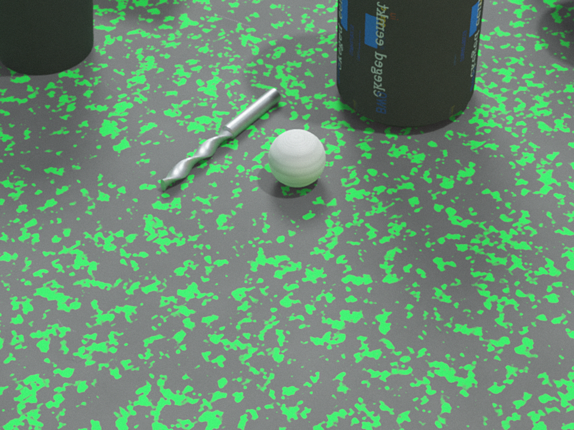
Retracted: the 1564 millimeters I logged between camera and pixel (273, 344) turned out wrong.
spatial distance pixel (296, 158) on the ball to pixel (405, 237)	58 millimeters.
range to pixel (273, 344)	496 millimeters.
